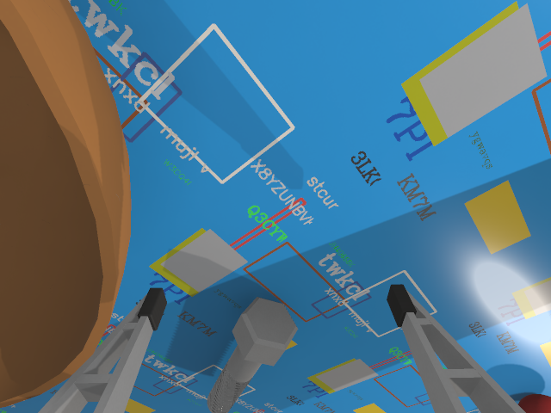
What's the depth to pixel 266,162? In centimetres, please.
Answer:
13.5 cm
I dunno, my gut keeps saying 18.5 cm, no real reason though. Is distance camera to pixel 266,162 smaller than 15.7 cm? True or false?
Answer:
true
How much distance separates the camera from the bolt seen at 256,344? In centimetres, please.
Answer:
15.8 cm
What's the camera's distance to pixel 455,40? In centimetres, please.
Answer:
10.9 cm
